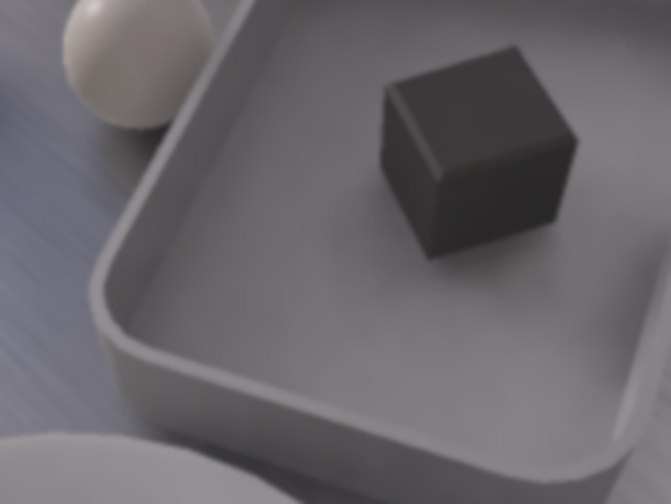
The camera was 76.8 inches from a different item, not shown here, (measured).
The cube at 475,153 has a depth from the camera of 9.9 inches.
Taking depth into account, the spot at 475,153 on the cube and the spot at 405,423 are 2.4 inches apart.
